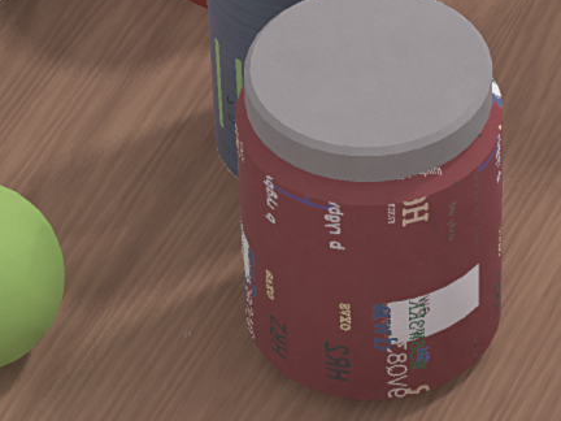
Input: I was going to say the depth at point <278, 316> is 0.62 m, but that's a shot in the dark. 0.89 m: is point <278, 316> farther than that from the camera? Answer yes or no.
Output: Yes
